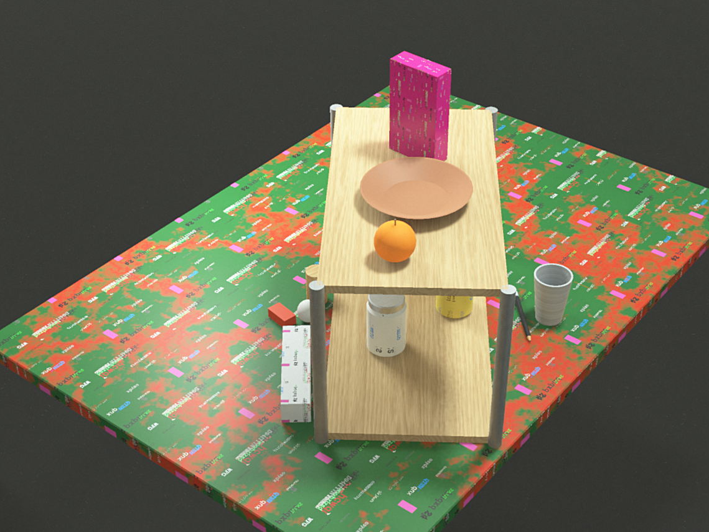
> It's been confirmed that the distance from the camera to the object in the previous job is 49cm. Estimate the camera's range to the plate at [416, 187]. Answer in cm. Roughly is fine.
About 191cm
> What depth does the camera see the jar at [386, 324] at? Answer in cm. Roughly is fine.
About 198cm
